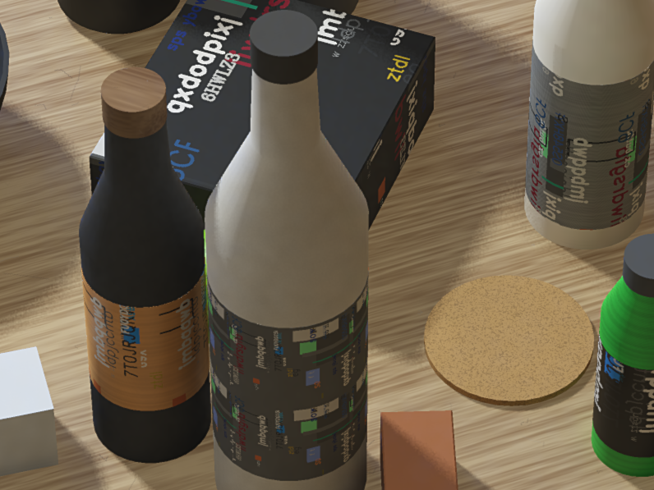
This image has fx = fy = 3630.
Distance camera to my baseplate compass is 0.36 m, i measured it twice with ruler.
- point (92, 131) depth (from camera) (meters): 2
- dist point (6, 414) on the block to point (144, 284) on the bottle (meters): 0.1
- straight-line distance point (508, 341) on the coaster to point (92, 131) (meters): 0.3
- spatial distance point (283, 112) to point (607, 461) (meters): 0.3
